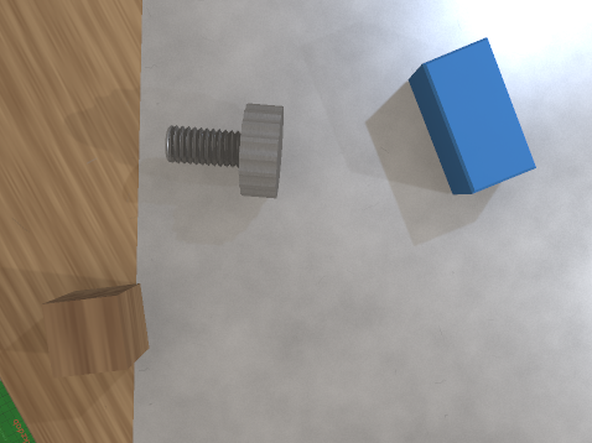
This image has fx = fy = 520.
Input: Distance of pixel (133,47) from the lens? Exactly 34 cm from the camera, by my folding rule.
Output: 34 cm
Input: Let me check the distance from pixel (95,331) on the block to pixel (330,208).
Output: about 16 cm
